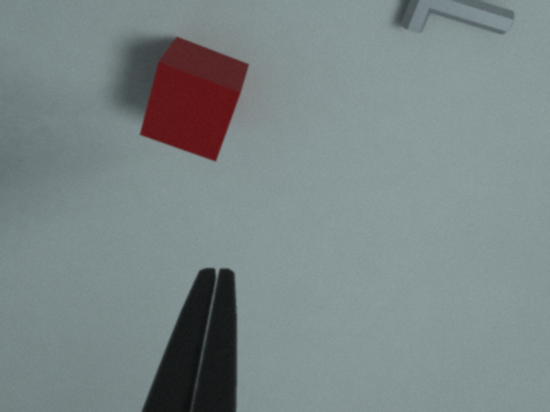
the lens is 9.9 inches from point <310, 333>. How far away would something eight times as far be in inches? 79.2 inches
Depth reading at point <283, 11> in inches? About 6.8 inches
